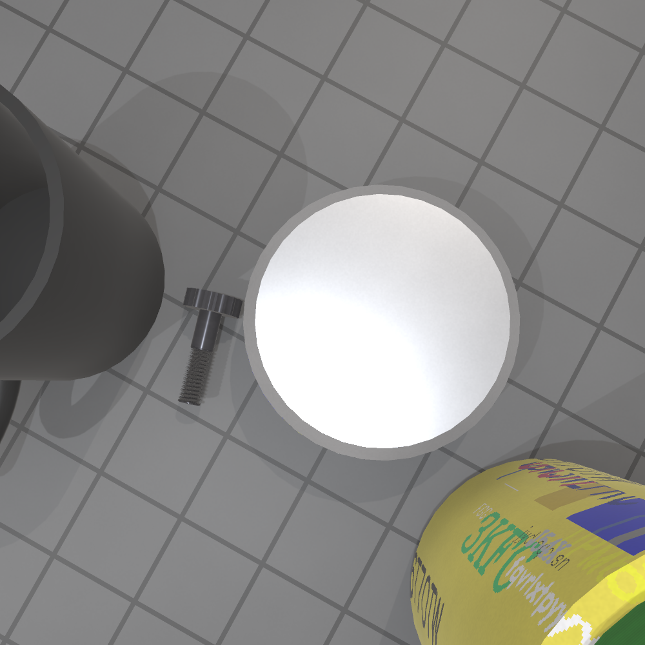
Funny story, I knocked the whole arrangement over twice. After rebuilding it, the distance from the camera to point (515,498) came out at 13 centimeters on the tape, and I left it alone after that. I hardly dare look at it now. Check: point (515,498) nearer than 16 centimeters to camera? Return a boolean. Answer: true
